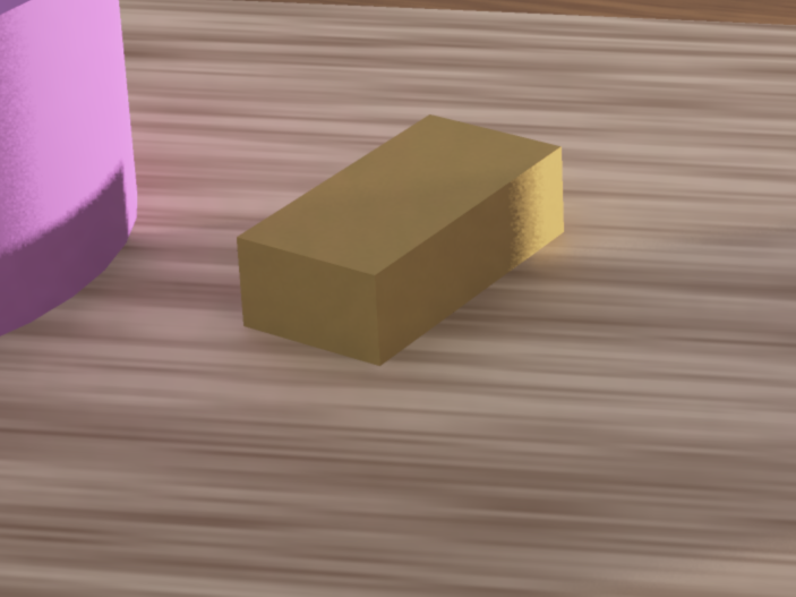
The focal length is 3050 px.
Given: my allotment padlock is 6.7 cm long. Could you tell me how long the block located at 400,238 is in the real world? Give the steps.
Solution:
Distance ≈ 45.0 cm
Endpoints: (261, 331), (553, 145)
Apparent size = sqrt((553 - 261)^2 + (331 - 145)^2) = 346 px
Actual size = distance * apparent size / focal length = 45.0 * 346 / 3050 = 5.1 cm
